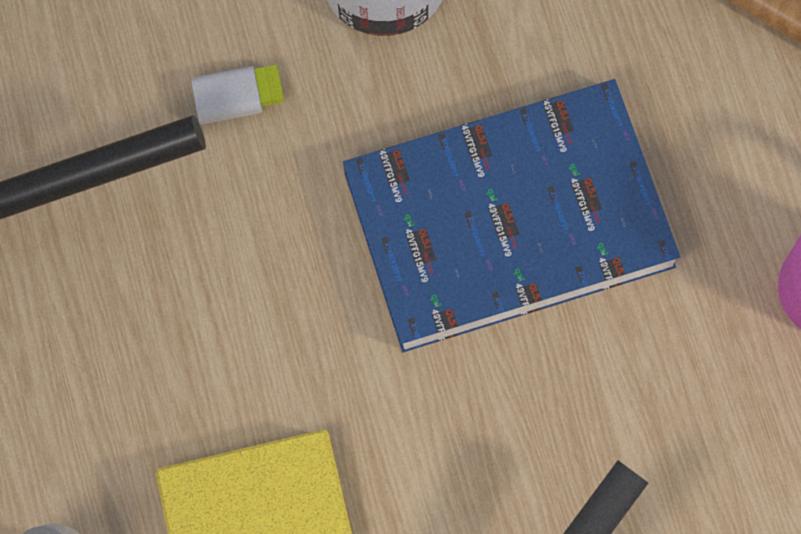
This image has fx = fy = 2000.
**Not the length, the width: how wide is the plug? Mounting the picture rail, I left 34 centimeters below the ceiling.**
Approximately 3 centimeters.

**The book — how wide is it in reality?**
About 12 centimeters across.

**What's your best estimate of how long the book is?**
Around 18 centimeters, longest side.

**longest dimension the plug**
Around 5 centimeters, longest side.

